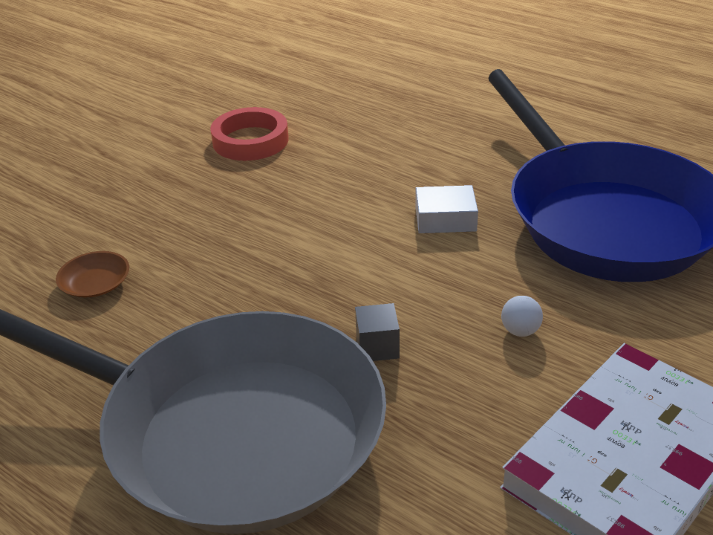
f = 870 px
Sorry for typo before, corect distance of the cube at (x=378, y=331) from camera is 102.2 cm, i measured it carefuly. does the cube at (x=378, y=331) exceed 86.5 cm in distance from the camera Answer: yes
